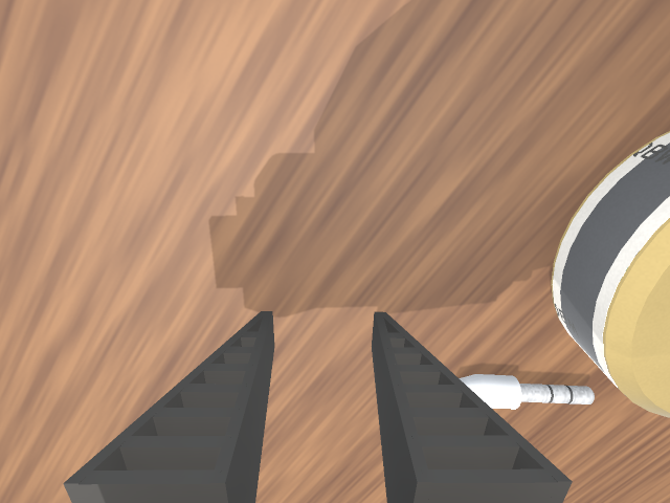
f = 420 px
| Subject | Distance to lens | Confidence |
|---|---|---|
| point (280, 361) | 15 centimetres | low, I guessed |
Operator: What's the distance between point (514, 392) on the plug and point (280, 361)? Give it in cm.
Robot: 8.2 centimetres.
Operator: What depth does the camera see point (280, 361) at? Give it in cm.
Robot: 14.5 centimetres.
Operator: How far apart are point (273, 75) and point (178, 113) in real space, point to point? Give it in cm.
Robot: 2.6 centimetres.
